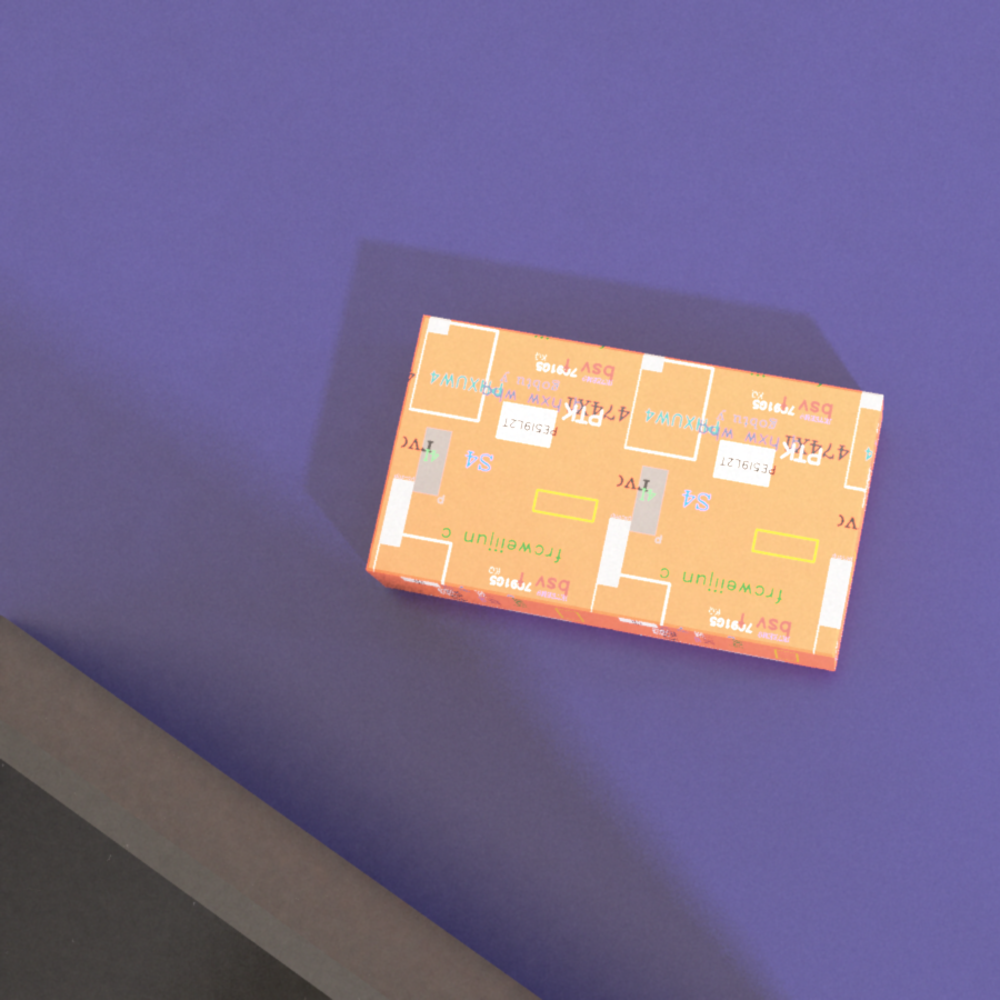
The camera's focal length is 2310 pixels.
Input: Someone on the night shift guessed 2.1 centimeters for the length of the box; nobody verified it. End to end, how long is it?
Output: 14.1 centimeters
